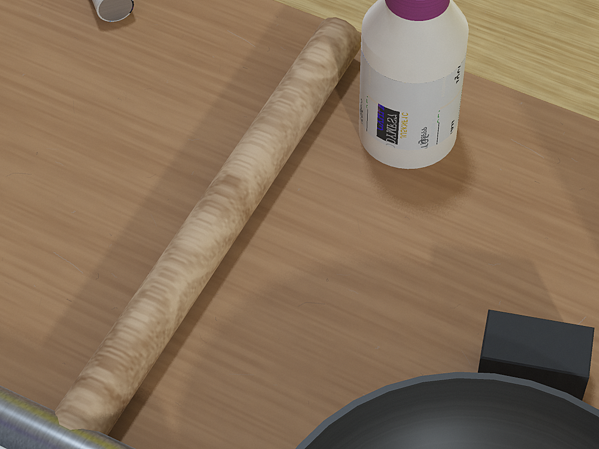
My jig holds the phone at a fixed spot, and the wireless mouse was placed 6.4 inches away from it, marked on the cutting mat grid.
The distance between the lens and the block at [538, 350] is 23.2 inches.
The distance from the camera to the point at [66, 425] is 22.8 inches.
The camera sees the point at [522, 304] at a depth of 25.2 inches.
